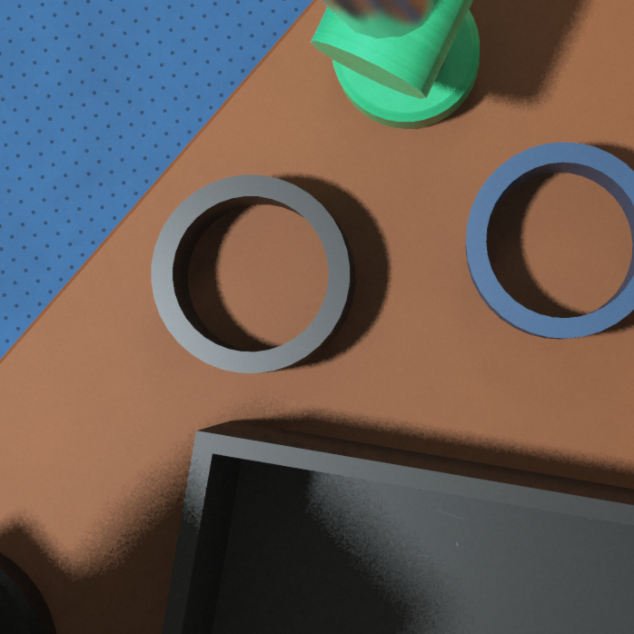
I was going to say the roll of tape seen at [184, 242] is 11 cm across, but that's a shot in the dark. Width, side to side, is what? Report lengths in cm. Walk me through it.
Depth ≈ 85.4 cm
Edge pixels: (152, 269), (354, 279)
Span in pixels = √((354 - 152)² + (279 - 269)²) = 202 px
Focal length ≈ 1760 px
Actual span = depth × span in pixels / focal length = 85.4 × 202 / 1760 = 9.8 cm
